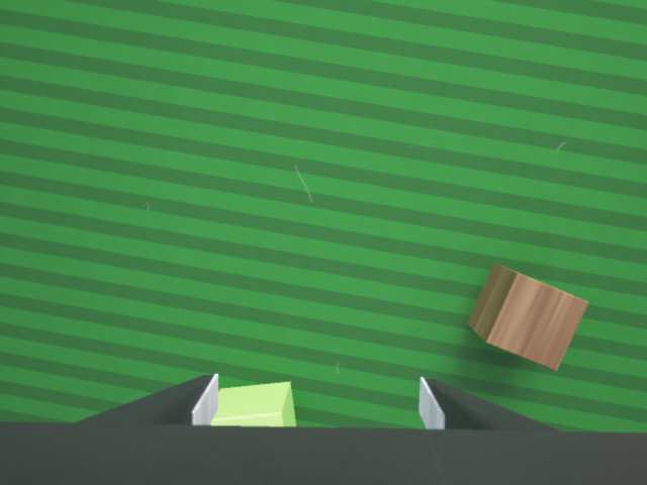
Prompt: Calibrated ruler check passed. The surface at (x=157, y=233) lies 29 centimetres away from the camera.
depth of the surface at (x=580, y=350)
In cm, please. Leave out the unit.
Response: 28.6

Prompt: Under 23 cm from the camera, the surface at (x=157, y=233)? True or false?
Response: False

